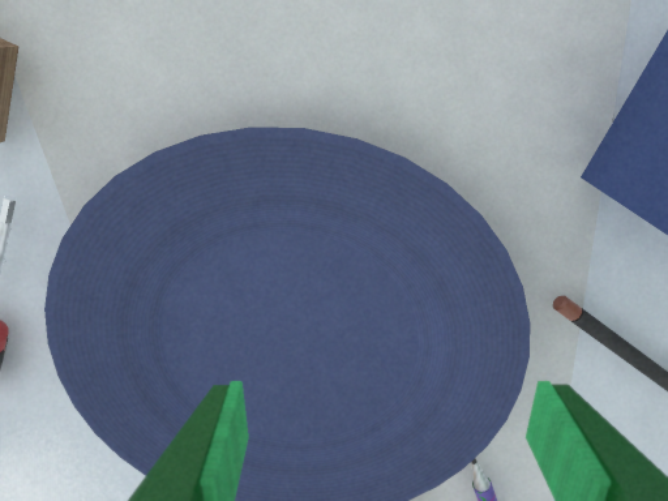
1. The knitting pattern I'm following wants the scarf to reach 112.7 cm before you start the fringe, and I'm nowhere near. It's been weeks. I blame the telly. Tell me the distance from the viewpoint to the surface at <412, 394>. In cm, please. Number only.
21.1
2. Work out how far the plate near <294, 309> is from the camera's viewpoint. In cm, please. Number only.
19.5
